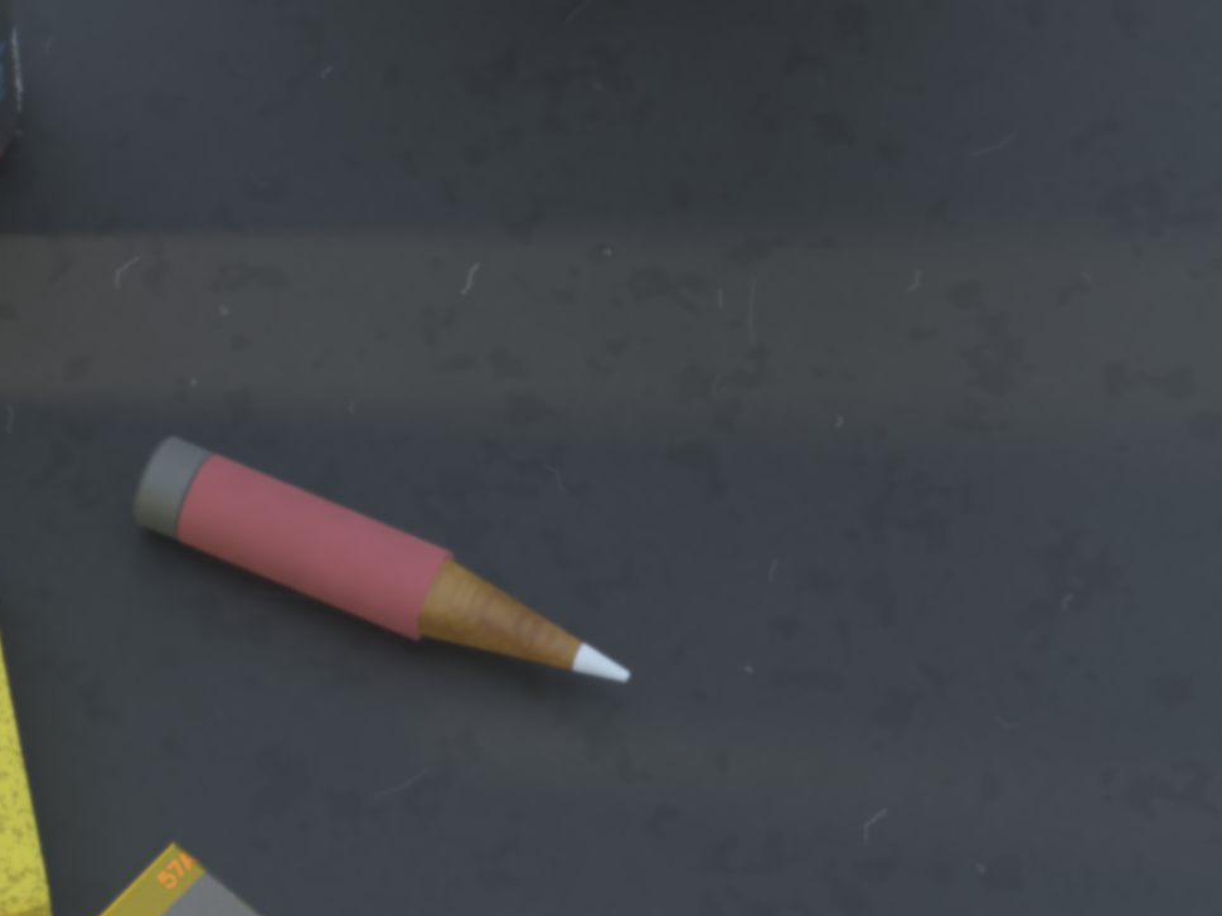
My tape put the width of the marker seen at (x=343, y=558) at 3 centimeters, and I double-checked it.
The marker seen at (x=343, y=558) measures 3 centimeters across.
